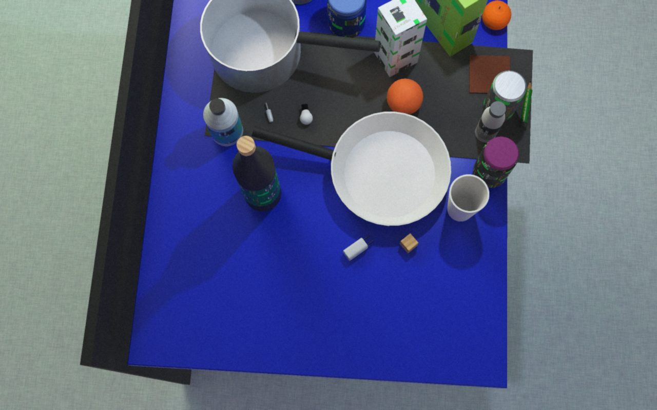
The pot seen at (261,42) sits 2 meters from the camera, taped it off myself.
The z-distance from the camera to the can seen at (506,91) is 1.8 meters.
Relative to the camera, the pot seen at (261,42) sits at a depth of 2 meters.
